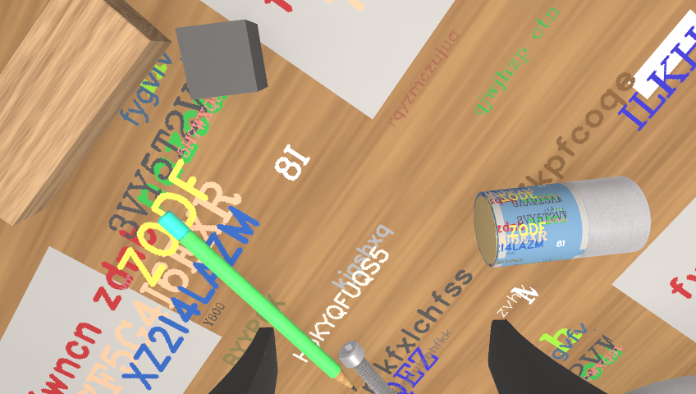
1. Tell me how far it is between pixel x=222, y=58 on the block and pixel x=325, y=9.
That's roughly 1.9 in.
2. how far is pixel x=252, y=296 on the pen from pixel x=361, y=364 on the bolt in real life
That's roughly 2.6 in.
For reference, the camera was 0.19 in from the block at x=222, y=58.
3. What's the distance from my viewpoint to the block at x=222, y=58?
About 6.1 in, going by the photo. Is 0.19 in a typo?
